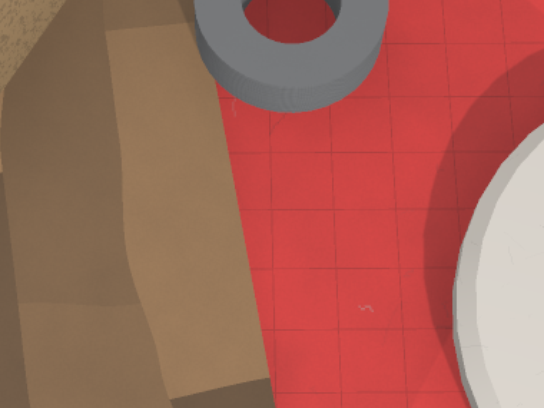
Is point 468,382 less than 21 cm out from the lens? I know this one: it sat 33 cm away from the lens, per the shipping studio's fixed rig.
No.
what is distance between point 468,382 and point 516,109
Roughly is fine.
~8 cm.
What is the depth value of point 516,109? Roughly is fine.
~37 cm.
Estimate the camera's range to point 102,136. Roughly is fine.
~36 cm.
